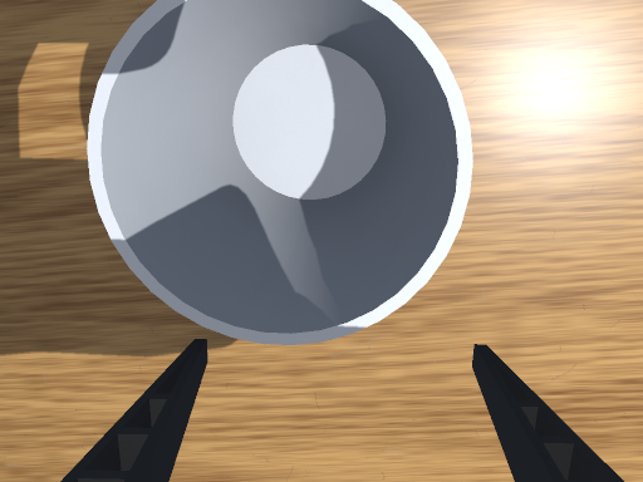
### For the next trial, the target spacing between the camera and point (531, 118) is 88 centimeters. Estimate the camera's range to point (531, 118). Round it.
20 centimeters.

